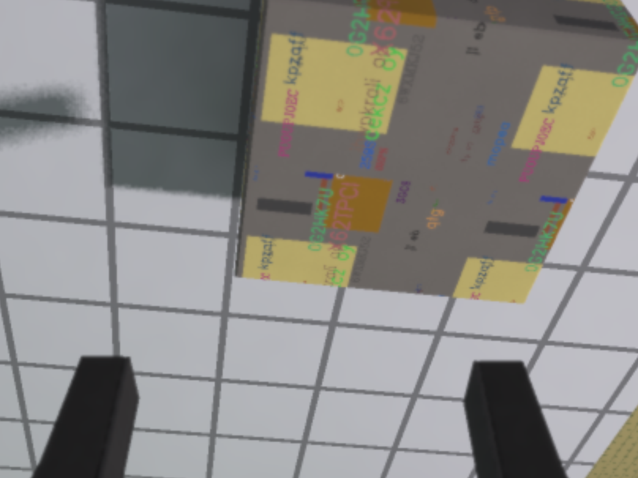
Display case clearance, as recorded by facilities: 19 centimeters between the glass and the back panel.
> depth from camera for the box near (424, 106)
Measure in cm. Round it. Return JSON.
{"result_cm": 19}
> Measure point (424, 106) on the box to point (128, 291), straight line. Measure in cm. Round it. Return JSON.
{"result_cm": 17}
